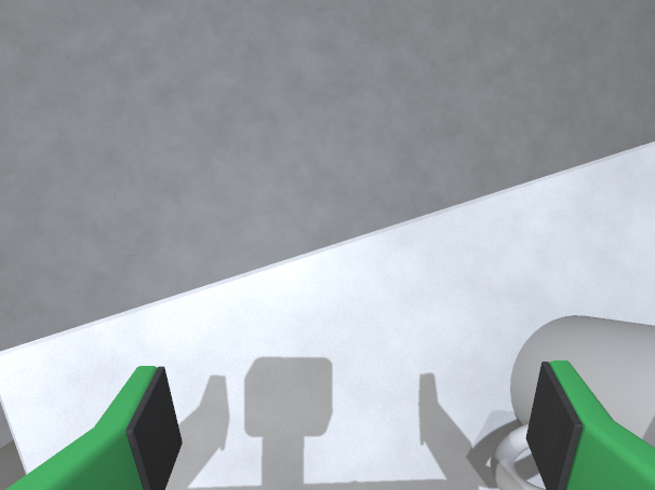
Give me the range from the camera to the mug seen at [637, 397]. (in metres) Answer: I'd estimate 0.171 m.
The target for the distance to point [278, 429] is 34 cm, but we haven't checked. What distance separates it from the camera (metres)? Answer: Looks like 0.242 m.
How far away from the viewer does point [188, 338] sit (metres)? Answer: Somewhere near 0.239 m.
